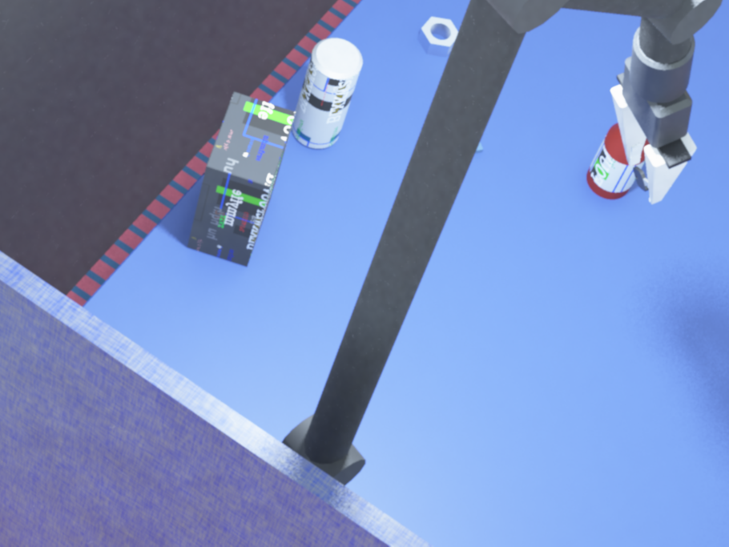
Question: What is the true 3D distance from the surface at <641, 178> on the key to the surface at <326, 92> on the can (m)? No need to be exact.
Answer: 0.4

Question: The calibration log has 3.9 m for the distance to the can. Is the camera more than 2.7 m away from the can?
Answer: Yes.

